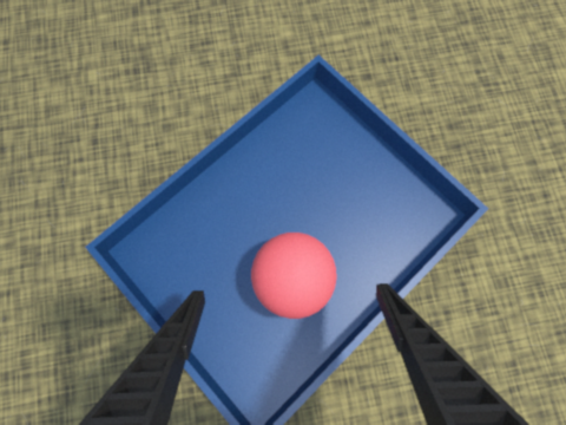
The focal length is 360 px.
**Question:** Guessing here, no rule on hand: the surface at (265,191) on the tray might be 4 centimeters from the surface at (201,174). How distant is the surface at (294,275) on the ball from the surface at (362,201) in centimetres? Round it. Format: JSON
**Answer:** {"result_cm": 10}

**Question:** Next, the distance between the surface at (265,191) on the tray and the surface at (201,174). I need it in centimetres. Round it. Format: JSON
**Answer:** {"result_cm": 5}

